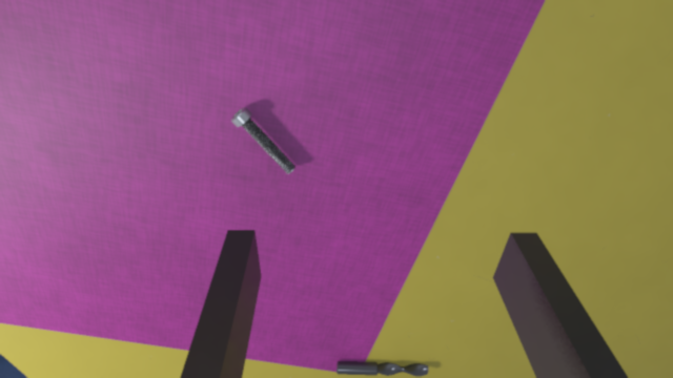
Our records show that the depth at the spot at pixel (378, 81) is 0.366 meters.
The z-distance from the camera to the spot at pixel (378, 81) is 0.366 meters.
